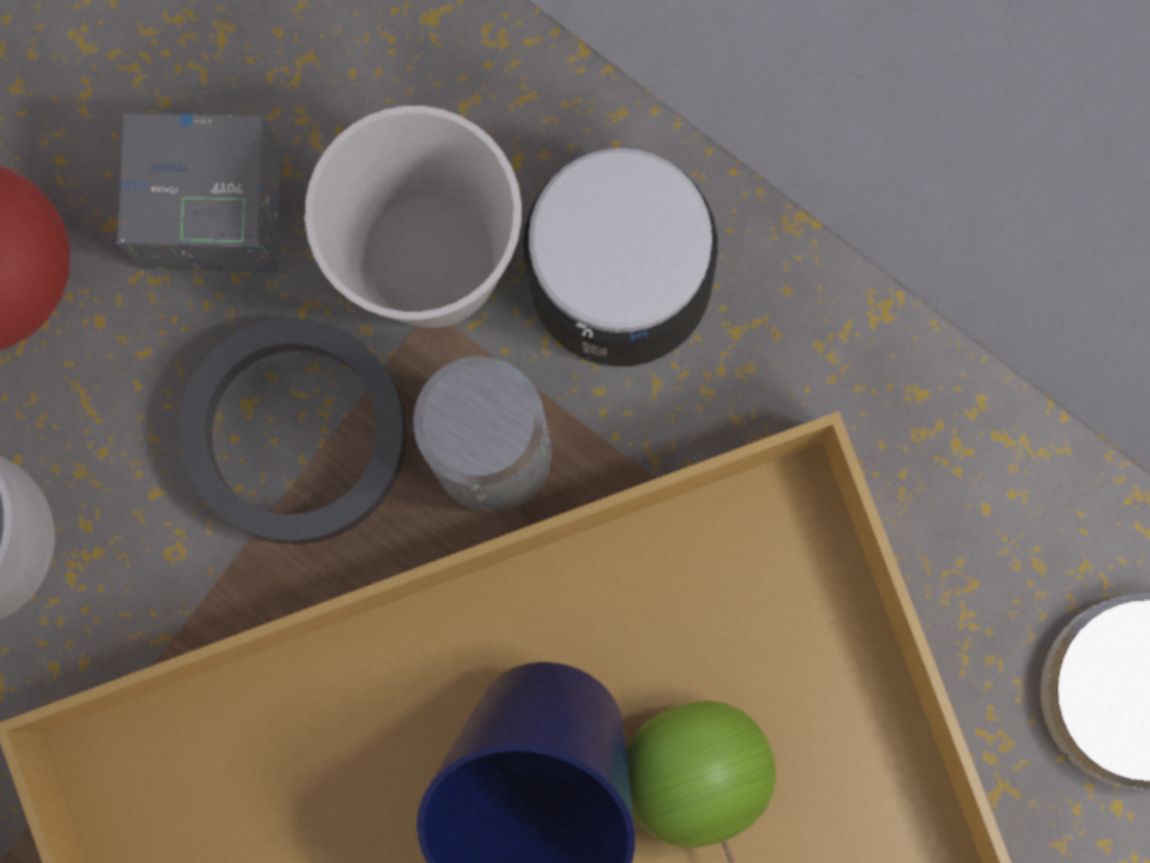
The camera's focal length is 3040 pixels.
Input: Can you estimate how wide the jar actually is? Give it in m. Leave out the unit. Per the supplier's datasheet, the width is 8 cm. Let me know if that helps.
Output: 0.08
